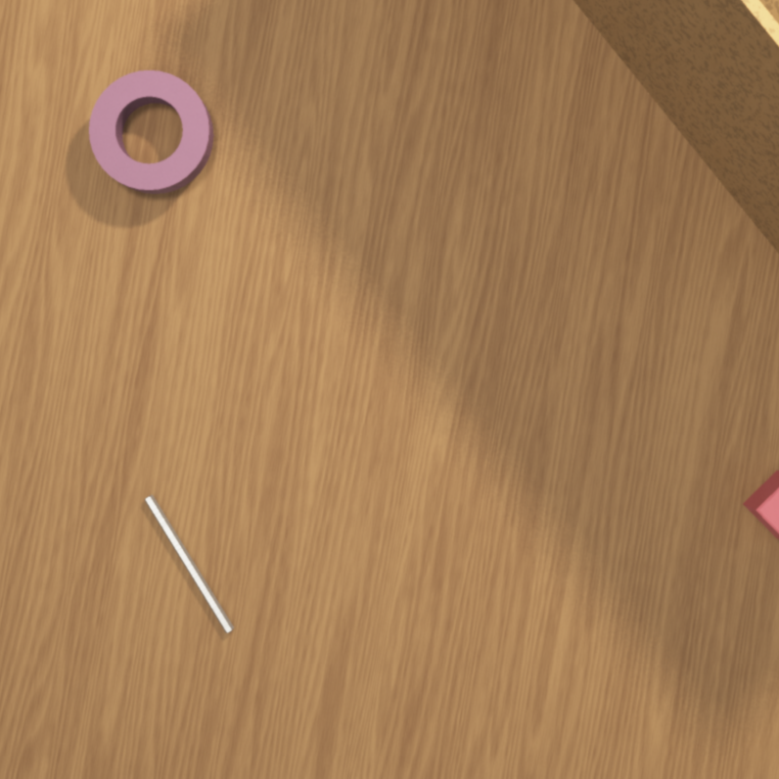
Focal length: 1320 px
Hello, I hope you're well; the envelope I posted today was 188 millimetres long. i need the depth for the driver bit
636 millimetres

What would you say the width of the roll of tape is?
59 millimetres

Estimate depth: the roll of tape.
626 millimetres

